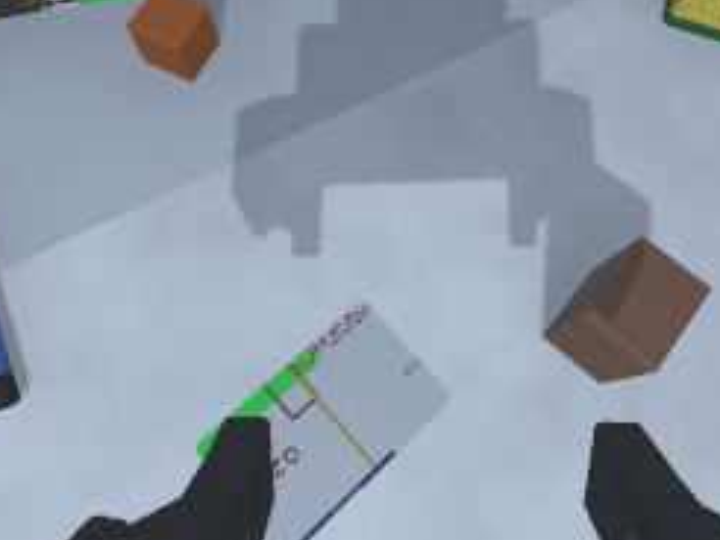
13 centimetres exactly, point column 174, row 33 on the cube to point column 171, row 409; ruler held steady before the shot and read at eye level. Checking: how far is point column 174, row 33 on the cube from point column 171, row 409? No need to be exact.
13 centimetres
